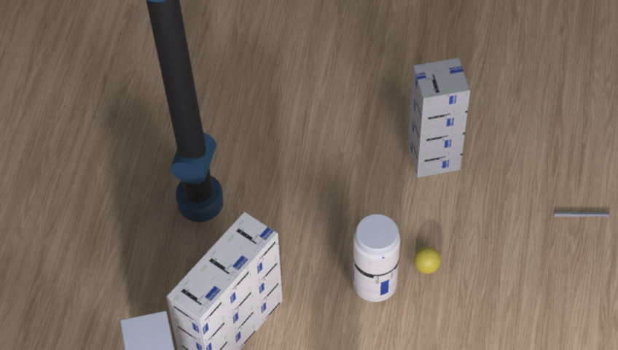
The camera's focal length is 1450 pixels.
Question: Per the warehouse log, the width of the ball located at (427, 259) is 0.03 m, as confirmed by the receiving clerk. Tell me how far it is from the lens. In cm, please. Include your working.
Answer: Physical span = 3.0 cm (given)
Edges: (414, 259), (440, 259)
Span in pixels = 440 − 414 = 26 px
Distance from the camera = focal length × physical span ÷ span in pixels = 1450 × 3.0 ÷ 26 = 167.3 cm
